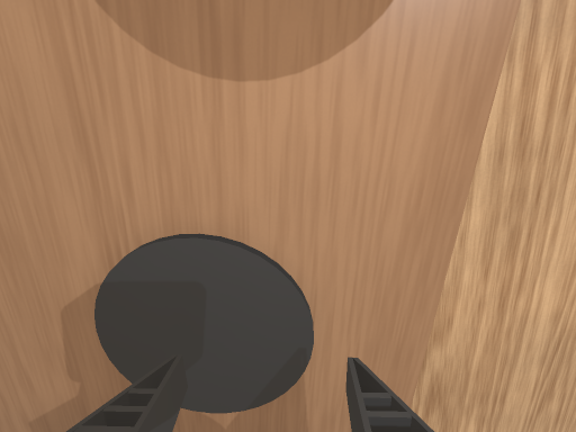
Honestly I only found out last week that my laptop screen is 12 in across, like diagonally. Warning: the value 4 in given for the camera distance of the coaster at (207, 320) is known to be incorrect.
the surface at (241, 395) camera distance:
6 in
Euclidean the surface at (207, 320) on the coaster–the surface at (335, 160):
3 in
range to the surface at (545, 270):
5 in
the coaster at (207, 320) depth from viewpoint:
5 in
